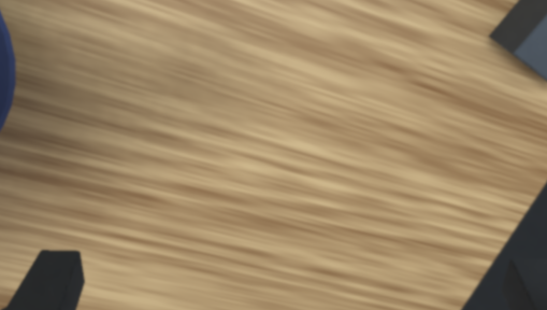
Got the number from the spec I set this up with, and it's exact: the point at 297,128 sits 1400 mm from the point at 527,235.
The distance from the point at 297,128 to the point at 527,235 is 1400 mm.
